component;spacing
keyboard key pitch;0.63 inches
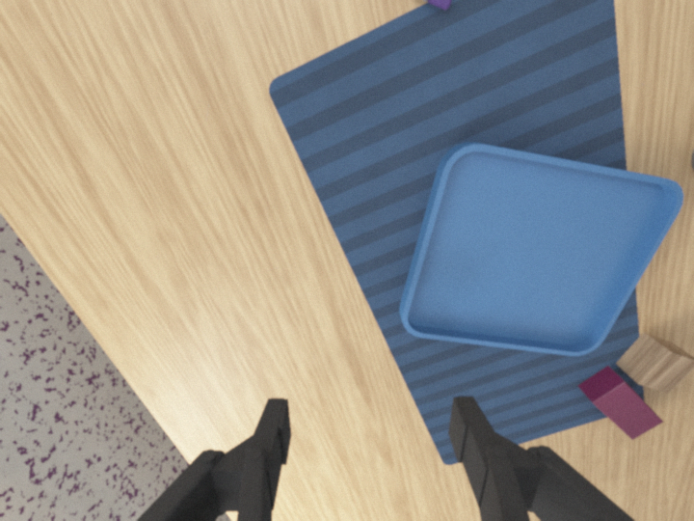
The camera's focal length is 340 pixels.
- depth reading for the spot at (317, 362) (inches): 12
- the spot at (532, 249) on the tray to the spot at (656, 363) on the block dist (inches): 6
